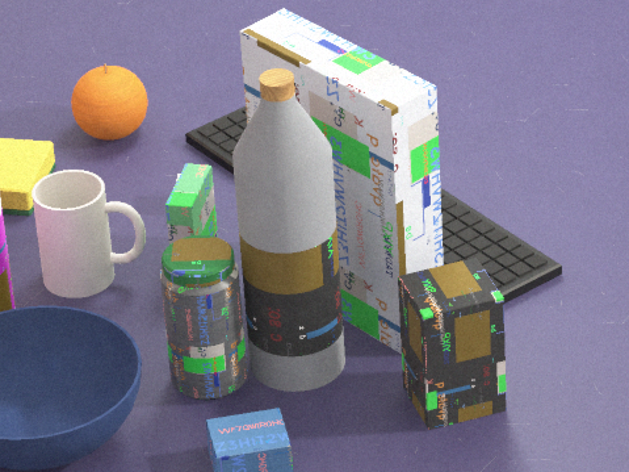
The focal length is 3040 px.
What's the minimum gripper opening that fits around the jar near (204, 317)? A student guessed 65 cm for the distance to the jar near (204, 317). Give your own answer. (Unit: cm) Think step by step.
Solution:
Distance from the camera ≈ 274.3 cm
Edges: (164, 321), (242, 313)
Size in pixels = sqrt((242 - 164)^2 + (321 - 313)^2) = 78 px
Physical size = distance from the camera * size in pixels / focal length = 274.3 * 78 / 3040 = 7.0 cm
